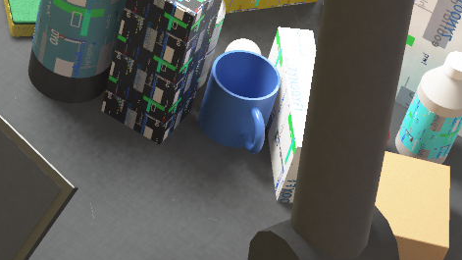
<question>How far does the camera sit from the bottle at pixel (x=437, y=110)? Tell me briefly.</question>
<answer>Approximately 1.62m.</answer>
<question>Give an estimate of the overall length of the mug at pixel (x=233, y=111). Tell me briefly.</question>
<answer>Around 0.11m long.</answer>
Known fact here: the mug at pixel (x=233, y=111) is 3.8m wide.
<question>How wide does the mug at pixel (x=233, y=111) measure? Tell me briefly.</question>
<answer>It looks closer to 0.07m, so I'd double-check that 3.8m.</answer>
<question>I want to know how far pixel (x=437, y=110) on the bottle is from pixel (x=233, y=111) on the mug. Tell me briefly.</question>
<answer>Approximately 0.22m.</answer>
